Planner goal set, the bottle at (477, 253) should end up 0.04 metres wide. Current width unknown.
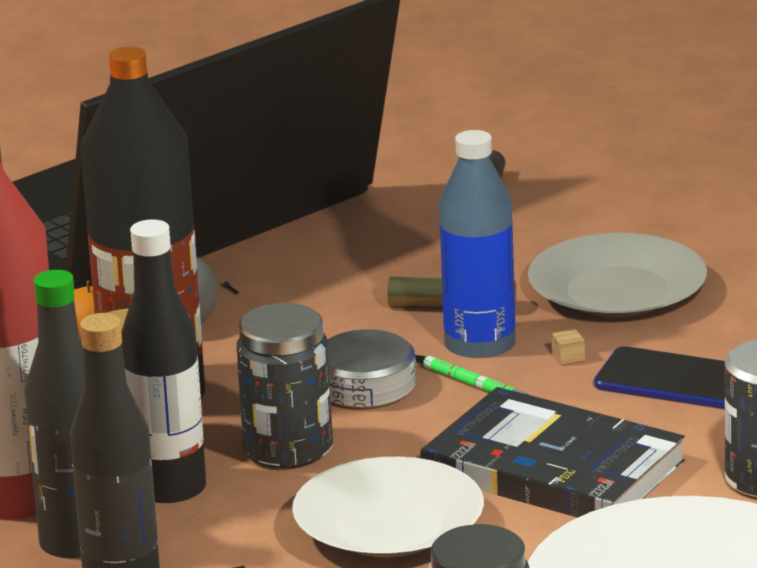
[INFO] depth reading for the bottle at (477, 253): 3.24 metres
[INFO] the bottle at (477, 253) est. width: 0.06 metres
